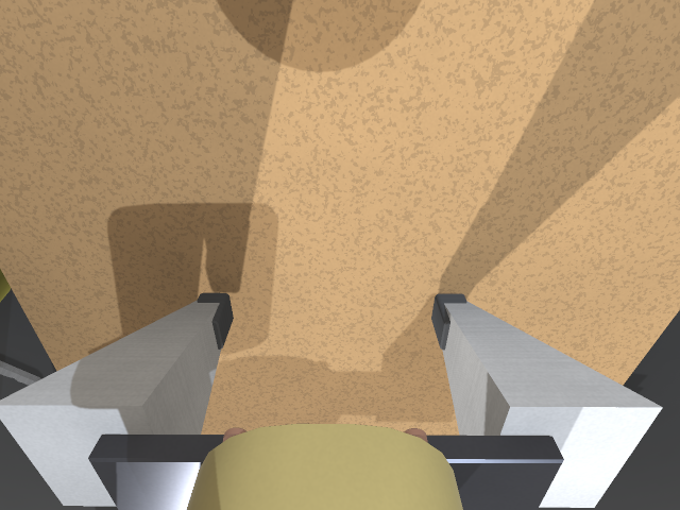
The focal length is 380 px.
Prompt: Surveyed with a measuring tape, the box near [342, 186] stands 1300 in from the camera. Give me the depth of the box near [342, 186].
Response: I think there's been a mix-up: it looks like 4.4 in, not 1300 in.

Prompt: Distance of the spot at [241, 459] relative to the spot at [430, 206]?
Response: Roughly 3.3 in.

